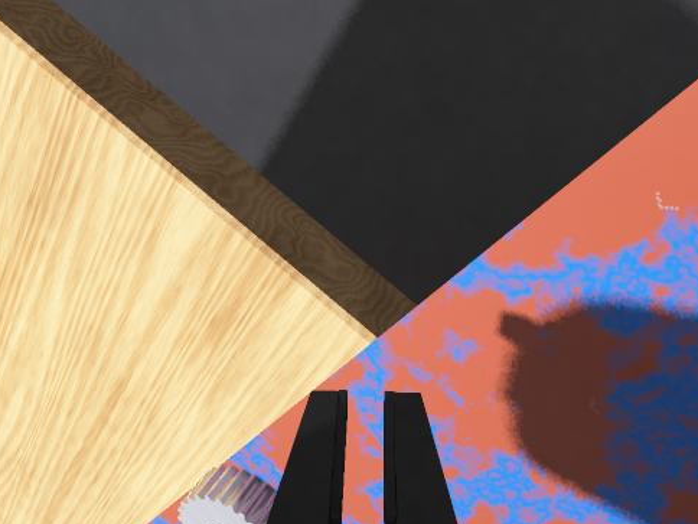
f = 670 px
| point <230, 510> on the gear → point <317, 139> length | 31 in |
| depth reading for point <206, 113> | 42 in |
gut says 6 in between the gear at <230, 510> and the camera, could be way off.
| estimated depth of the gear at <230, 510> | 10 in |
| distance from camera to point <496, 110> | 34 in |
